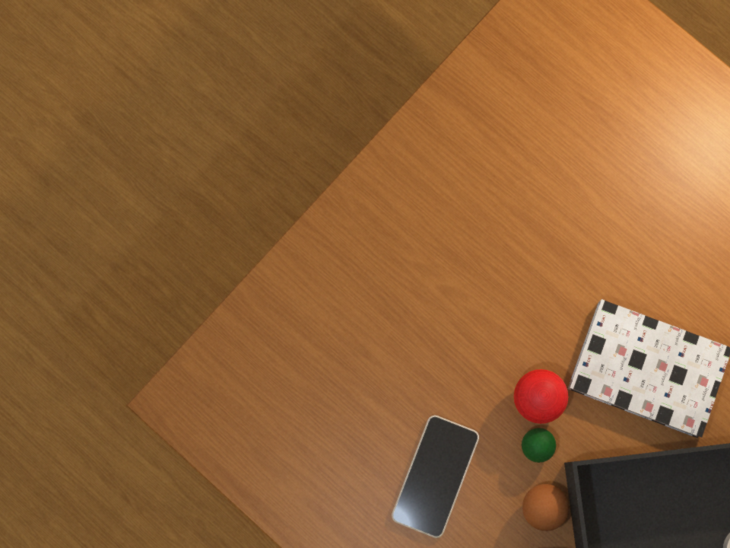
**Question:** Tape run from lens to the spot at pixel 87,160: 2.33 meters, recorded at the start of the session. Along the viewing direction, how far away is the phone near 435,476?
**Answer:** 1.56 meters from the camera.

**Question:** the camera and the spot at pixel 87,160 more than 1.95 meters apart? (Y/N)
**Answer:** Y

